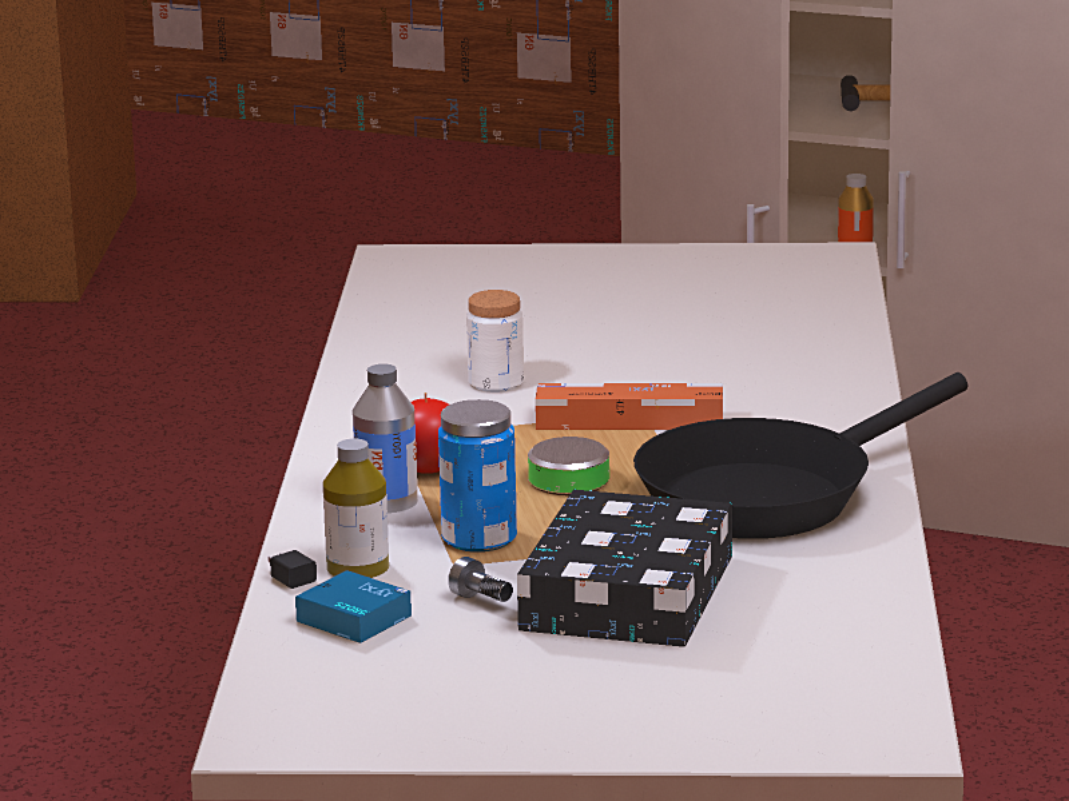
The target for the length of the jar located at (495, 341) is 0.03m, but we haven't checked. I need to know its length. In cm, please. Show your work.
Distance from the camera ≈ 356.0 cm
Endpoints: (495, 290), (495, 391)
Size in pixels = 391 - 290 = 101 px
Focal length ≈ 3180 px
True size = distance from the camera · size in pixels / focal length = 356.0 · 101 / 3180 = 11.3 cm
